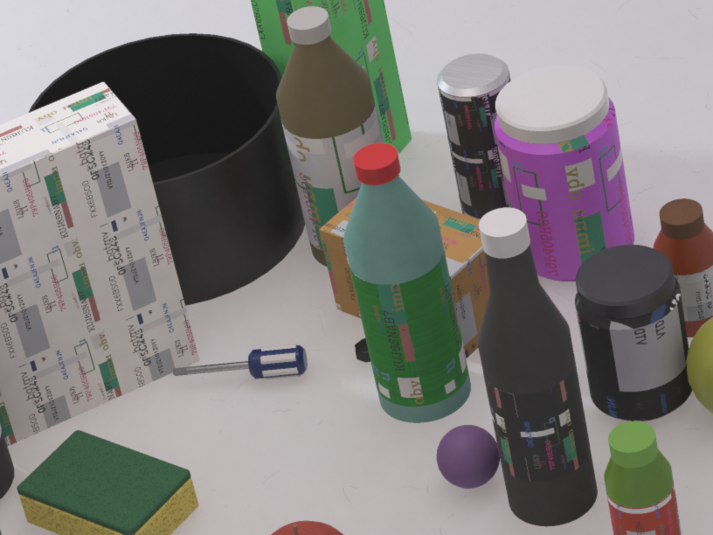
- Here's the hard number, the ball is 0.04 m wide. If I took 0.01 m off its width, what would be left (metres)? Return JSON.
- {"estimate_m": 0.03}
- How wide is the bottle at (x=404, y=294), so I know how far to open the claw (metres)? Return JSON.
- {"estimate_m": 0.06}
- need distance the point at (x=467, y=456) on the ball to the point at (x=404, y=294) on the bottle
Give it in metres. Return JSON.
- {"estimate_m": 0.11}
